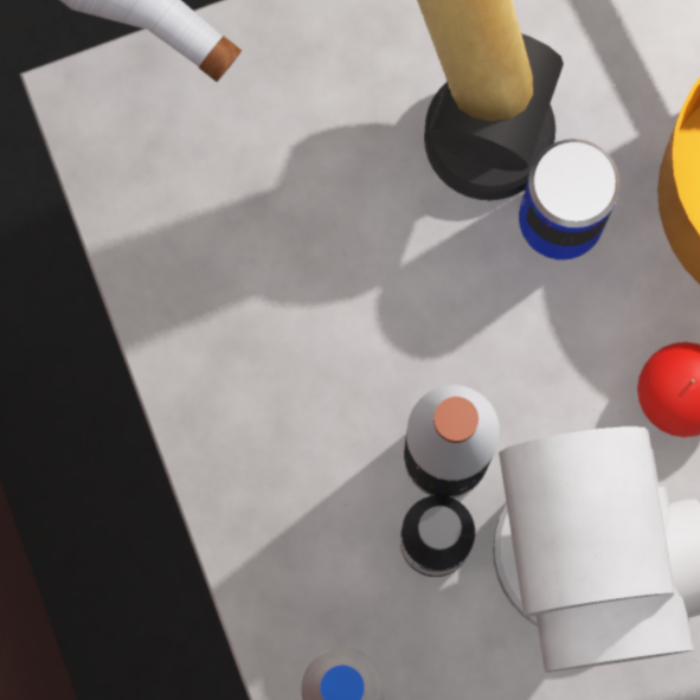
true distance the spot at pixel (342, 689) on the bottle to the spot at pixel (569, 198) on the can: 39 centimeters
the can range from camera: 170 centimeters
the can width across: 6 centimeters
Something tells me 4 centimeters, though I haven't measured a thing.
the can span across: 6 centimeters
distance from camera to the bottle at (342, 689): 160 centimeters
